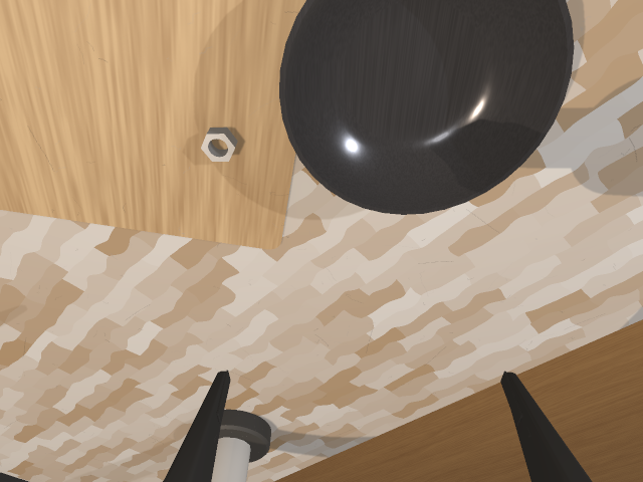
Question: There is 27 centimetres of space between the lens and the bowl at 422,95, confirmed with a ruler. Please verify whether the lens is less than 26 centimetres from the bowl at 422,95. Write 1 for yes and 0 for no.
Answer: 0

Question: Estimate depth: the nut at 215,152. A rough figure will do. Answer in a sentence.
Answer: That's 29 centimetres.

